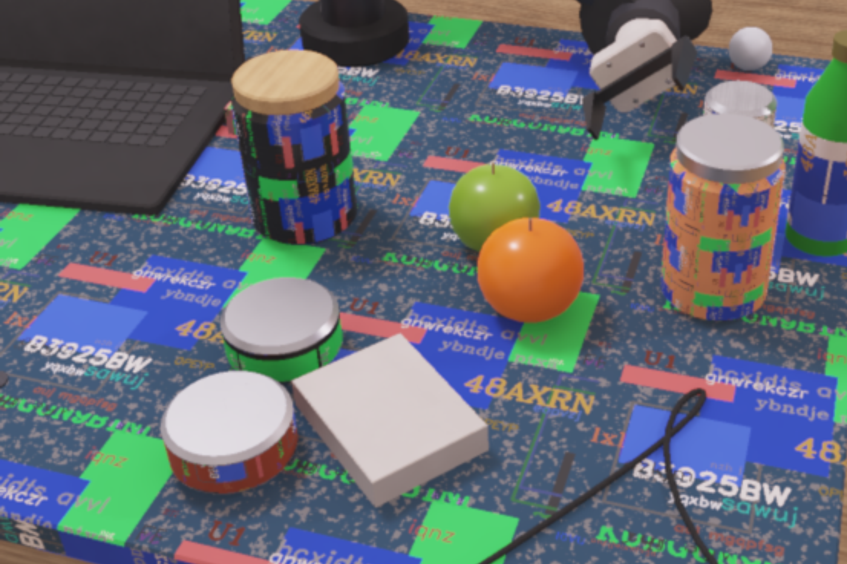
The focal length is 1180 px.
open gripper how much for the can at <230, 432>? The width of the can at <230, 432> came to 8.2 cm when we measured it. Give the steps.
Actual span = 8.2 cm (given)
There's nothing to calculate: the width is 8.2 cm.
